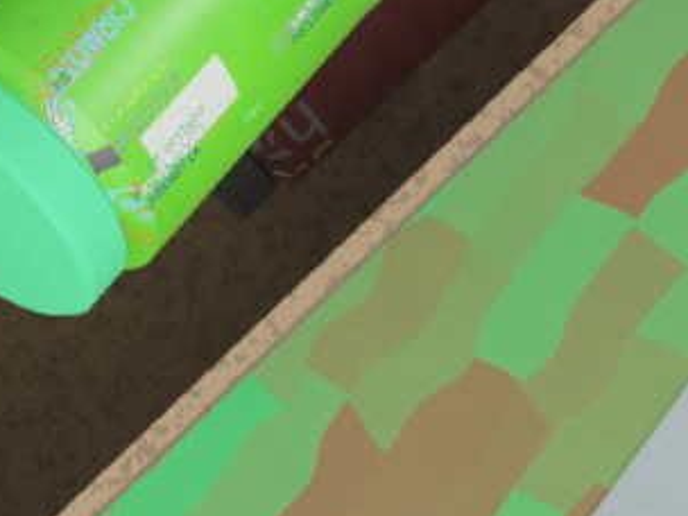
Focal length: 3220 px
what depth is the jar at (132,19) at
Around 70 cm

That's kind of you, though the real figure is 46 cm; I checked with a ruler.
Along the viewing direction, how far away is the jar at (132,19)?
46 cm

